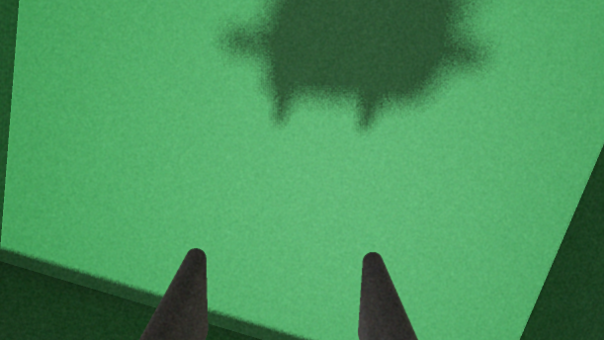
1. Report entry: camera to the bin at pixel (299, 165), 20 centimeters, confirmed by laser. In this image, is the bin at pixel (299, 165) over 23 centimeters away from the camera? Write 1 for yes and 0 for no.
0
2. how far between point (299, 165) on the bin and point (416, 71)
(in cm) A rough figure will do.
6
